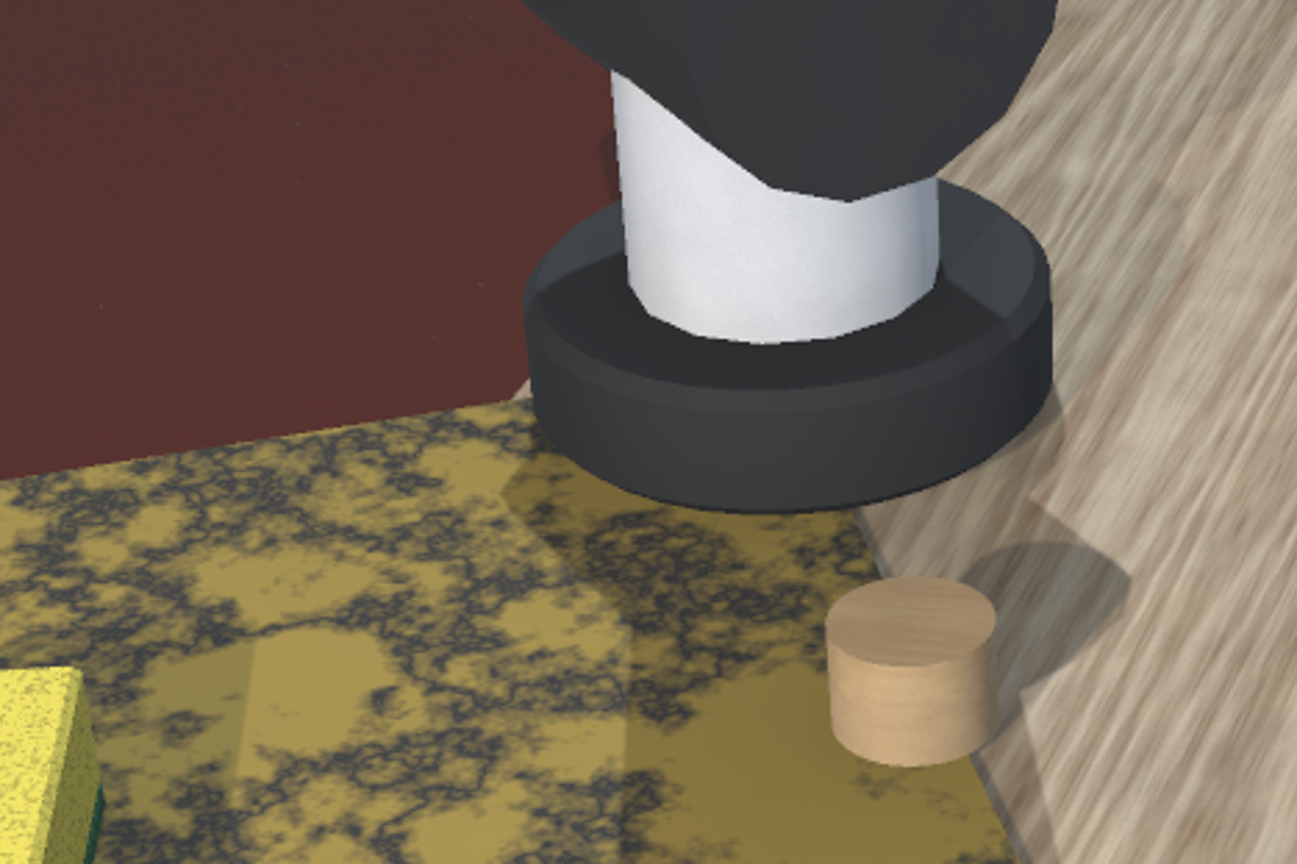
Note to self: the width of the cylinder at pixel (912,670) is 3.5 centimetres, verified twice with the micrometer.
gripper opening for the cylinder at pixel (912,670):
3.5 centimetres
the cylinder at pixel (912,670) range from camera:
80.1 centimetres
